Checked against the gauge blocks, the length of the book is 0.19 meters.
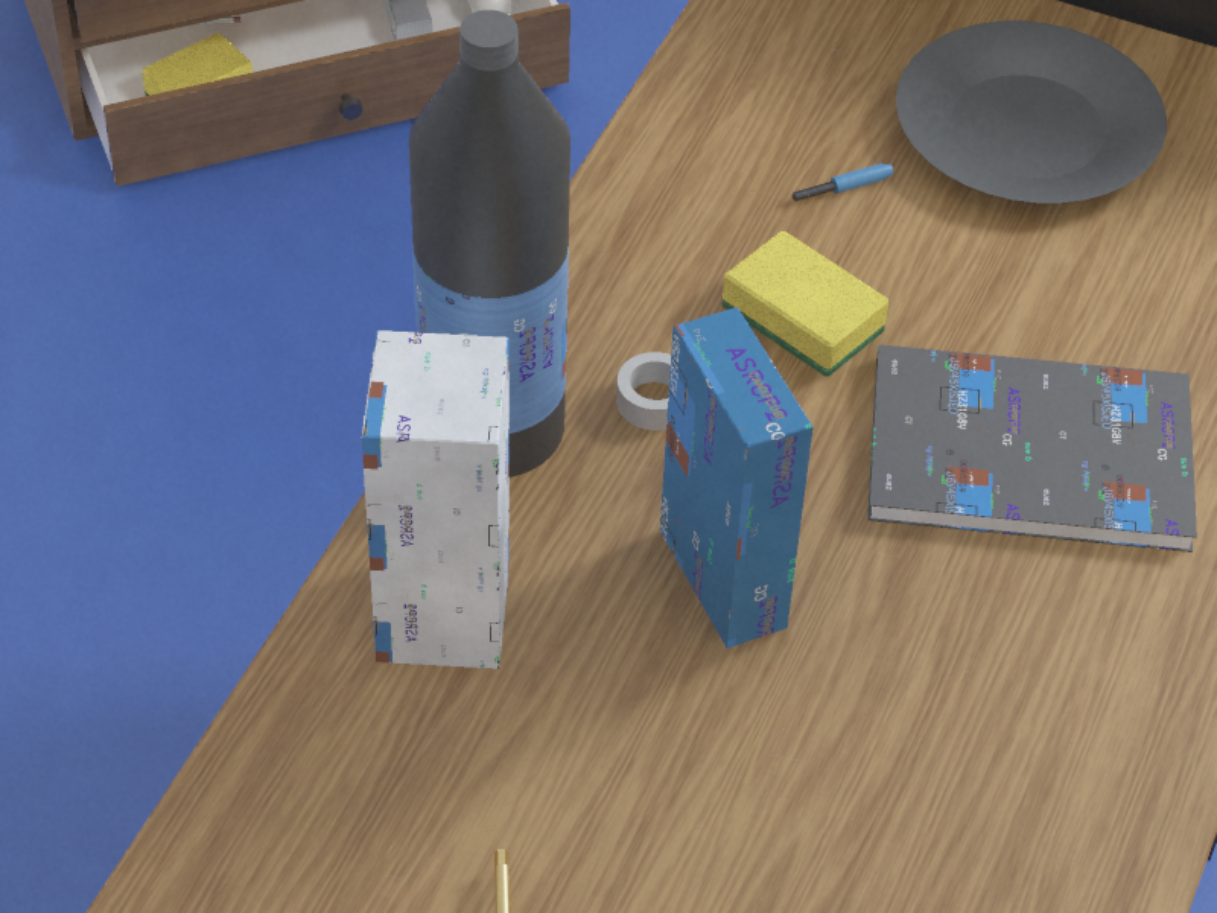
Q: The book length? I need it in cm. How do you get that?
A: Real size ≈ 19.0 cm (your figure)
No estimate is needed, so the answer is 19.0 cm.
